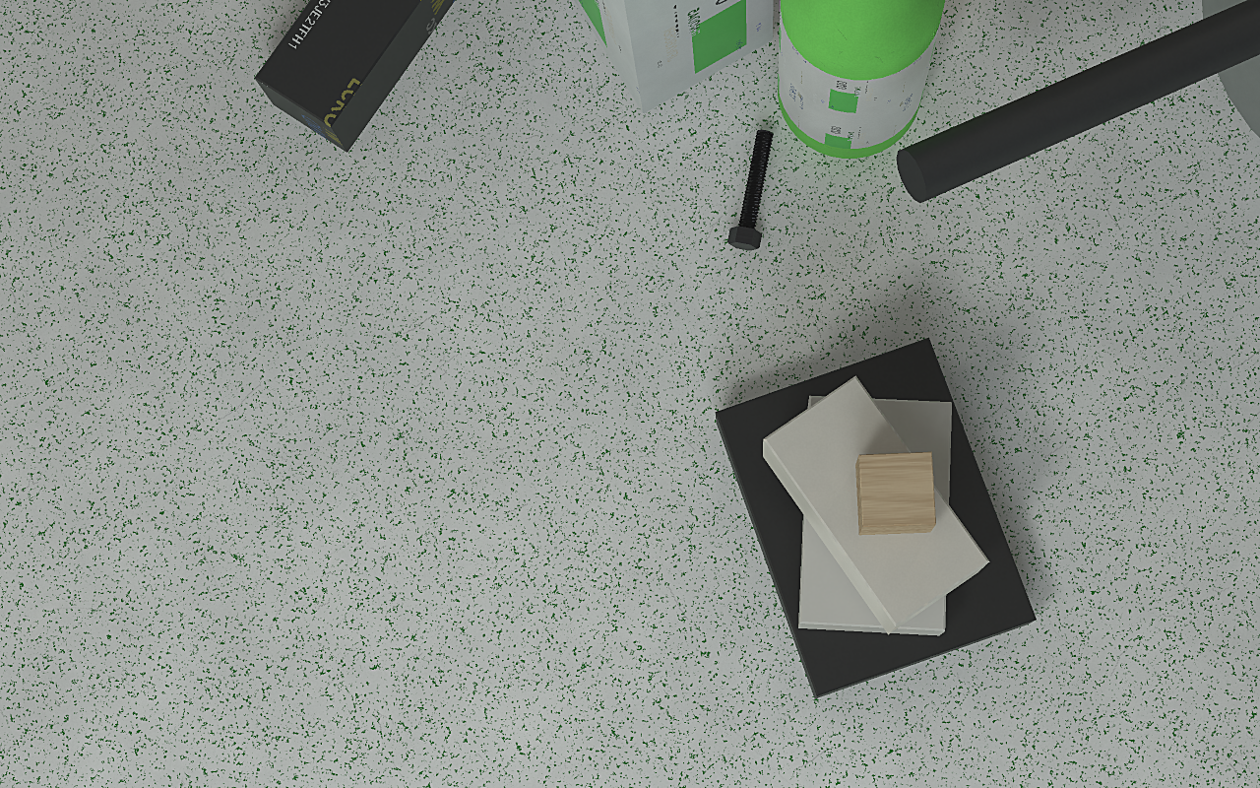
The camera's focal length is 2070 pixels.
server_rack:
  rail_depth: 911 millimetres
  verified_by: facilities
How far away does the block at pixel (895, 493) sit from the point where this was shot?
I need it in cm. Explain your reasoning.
True size ≈ 2.8 cm
Edge pixels: (857, 495), (933, 491)
Apparent size = √((933 - 857)² + (495 - 491)²) = 76 px
Distance = focal length · true size / apparent size = 2070 · 2.8 / 76 = 76.3 cm
